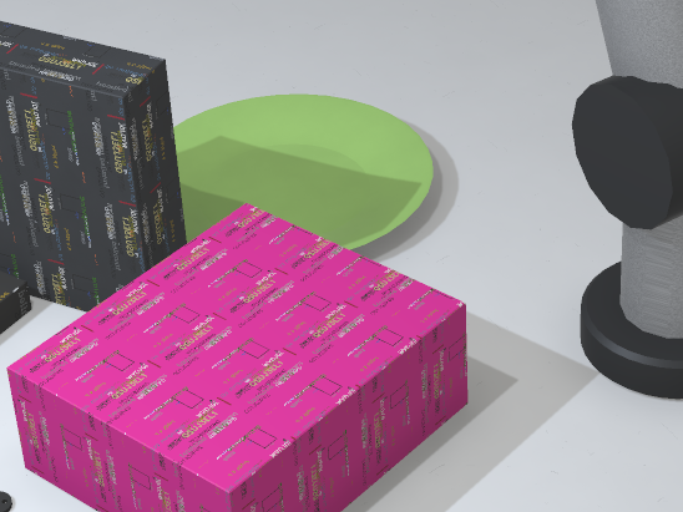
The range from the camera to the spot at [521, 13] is 194 cm.
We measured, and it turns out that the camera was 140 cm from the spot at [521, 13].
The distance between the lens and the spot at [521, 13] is 140 cm.
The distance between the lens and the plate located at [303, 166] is 126 cm.
